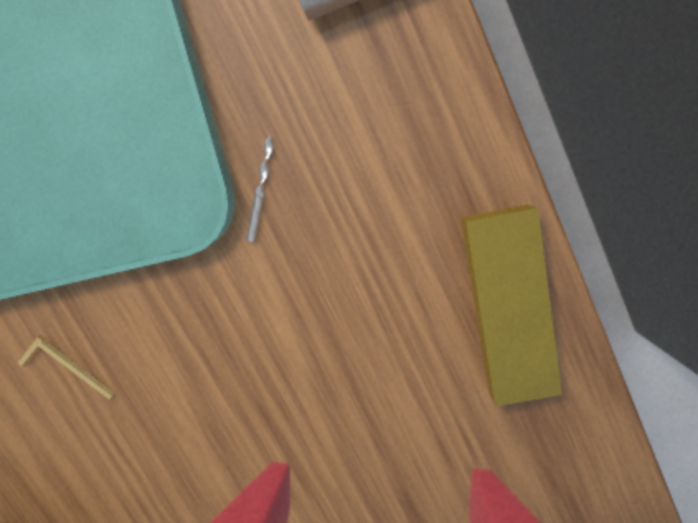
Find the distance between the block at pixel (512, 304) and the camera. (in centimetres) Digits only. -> 32.6
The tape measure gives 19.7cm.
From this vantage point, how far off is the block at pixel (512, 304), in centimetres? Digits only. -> 19.7
